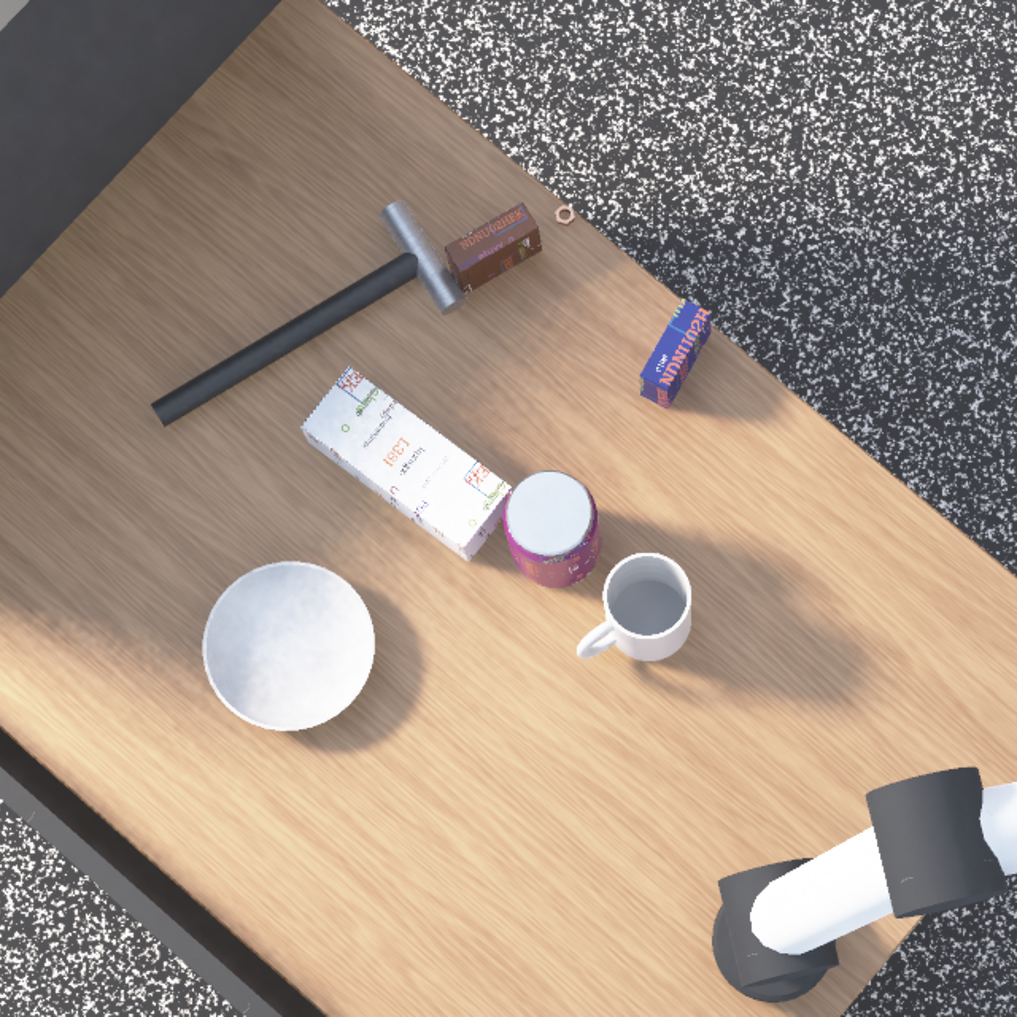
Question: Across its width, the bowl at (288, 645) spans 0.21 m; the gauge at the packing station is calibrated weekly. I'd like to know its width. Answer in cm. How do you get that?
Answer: True size ≈ 21.0 cm (as stated)
So the width is 21.0 cm.
